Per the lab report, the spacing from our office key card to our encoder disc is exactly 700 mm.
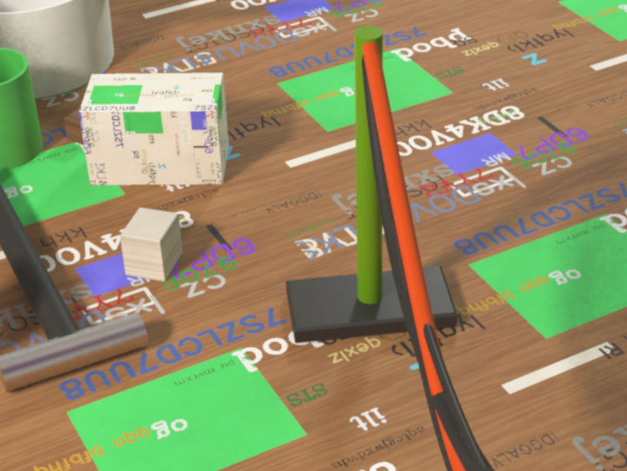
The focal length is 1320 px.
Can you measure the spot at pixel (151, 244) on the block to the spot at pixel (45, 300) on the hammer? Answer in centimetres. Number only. 9.5
